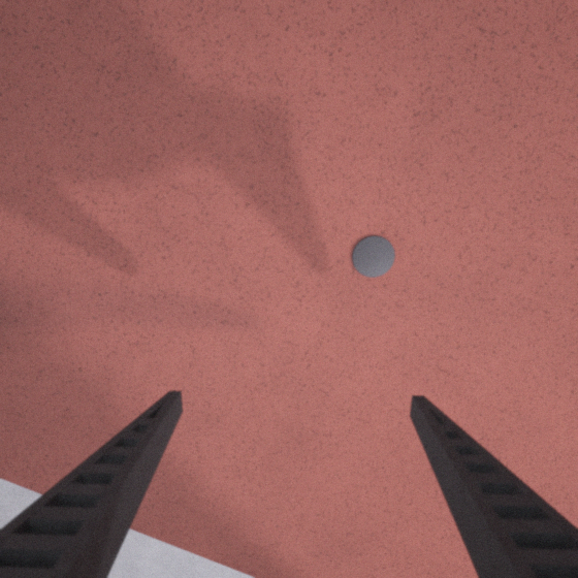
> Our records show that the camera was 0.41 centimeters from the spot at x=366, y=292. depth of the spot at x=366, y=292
Roughly 20.4 centimeters. The 0.41 centimeters figure must have the wrong number or unit.
